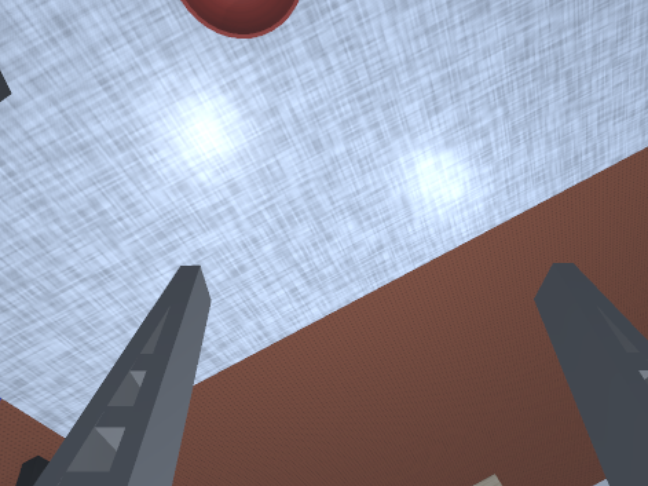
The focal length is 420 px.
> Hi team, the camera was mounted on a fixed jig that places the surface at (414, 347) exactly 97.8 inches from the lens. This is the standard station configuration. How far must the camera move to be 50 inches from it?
47.8 inches
